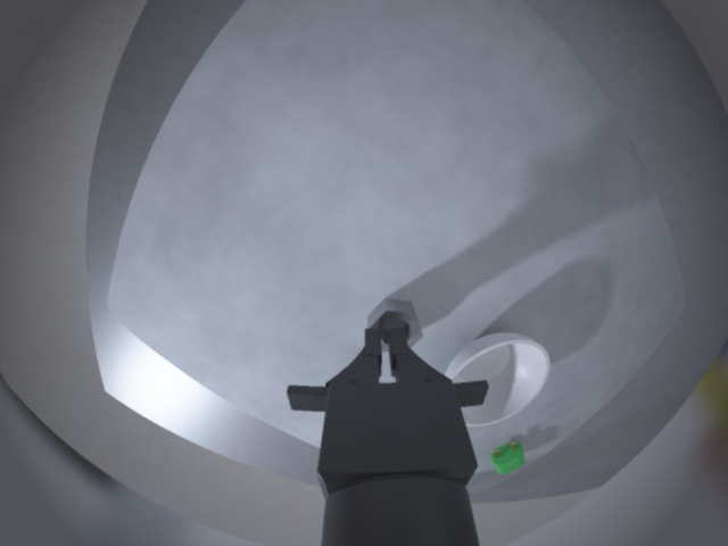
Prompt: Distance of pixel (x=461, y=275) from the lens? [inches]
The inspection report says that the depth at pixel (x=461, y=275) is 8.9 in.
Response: 8.9 in.

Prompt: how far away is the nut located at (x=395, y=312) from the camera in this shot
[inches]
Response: Approximately 8.4 in.

